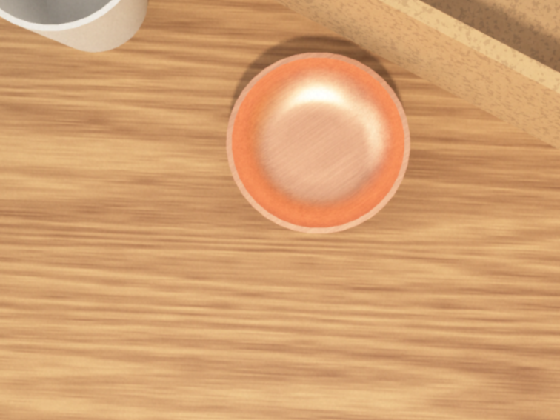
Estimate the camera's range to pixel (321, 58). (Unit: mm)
396

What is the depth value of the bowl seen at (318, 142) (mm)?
414

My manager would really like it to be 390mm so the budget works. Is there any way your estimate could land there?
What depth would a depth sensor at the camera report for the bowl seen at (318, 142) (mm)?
414

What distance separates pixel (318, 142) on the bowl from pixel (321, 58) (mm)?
49

